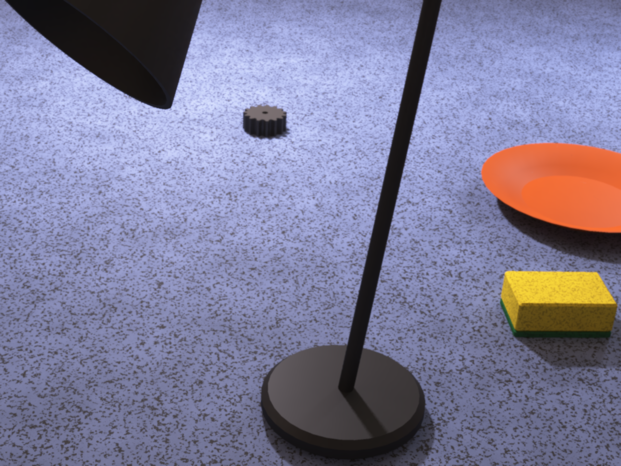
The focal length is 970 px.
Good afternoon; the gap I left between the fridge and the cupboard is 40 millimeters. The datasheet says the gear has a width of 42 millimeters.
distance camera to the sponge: 648 millimeters.
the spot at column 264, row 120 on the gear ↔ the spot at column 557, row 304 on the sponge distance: 382 millimeters.
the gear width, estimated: 42 millimeters.
